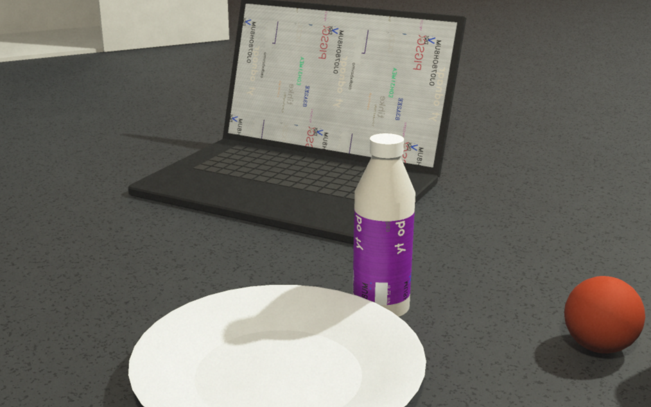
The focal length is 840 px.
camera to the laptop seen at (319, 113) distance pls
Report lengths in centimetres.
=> 118.1 centimetres
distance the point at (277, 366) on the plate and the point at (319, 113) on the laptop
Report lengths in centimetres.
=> 54.8 centimetres
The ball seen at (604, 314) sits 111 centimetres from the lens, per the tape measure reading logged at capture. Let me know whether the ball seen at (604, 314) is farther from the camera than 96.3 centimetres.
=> Yep
